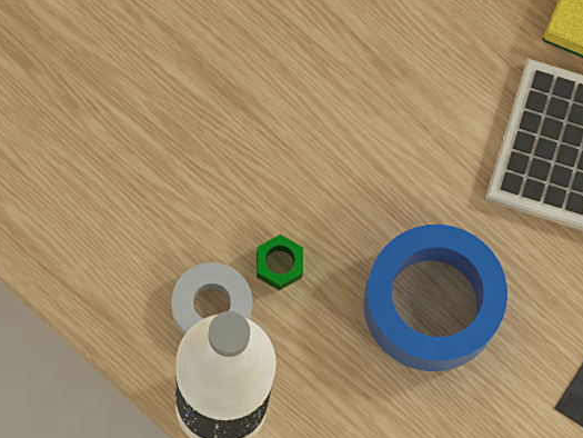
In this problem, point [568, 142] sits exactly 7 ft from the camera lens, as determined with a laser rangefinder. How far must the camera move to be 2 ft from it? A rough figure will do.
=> 5 ft.
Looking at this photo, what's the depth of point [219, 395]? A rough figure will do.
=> Roughly 6 ft.
